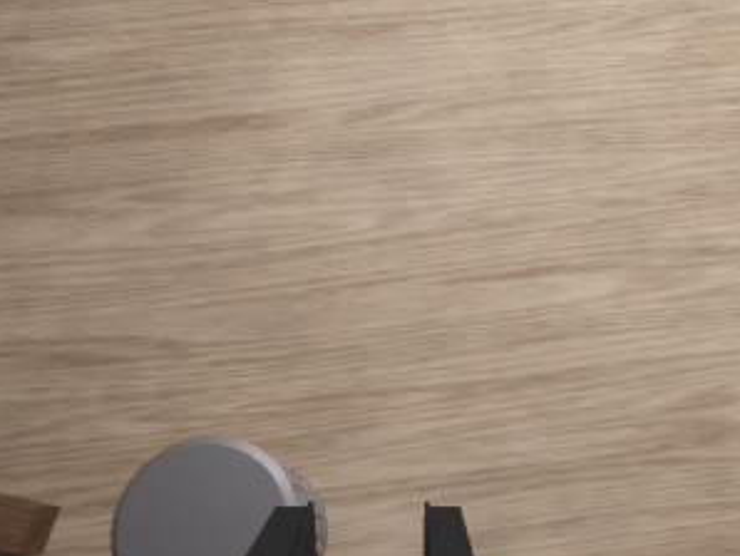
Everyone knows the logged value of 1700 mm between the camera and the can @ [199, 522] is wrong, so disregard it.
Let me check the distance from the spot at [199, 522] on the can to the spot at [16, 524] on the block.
143 mm
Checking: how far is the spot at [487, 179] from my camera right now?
445 mm
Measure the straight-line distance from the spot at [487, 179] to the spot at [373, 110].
87 mm
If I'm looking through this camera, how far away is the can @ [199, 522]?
273 mm
